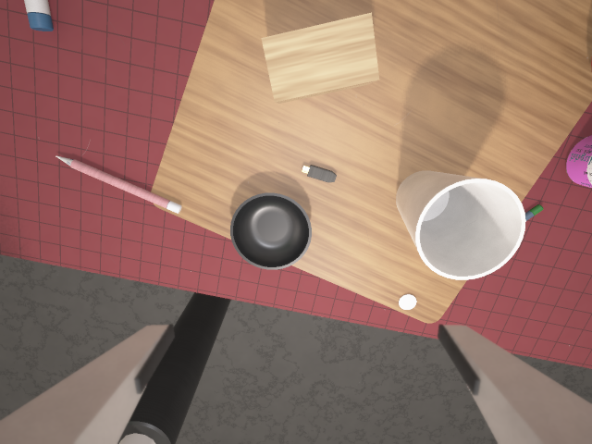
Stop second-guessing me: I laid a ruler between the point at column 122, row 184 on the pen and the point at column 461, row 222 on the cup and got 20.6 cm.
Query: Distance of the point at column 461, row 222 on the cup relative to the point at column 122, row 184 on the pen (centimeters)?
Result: 20.6
